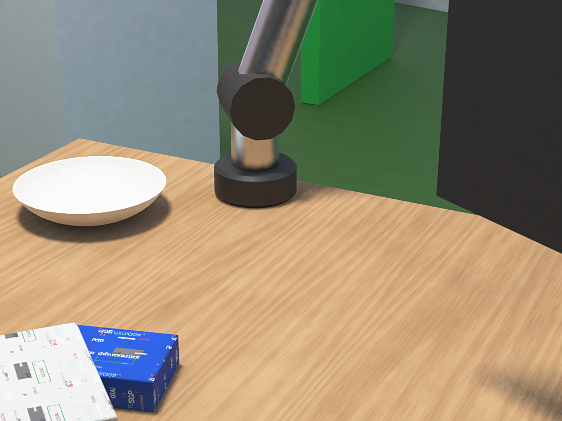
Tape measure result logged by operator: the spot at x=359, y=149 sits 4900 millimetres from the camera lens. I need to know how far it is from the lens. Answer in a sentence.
The camera is 4900 millimetres from the spot at x=359, y=149.

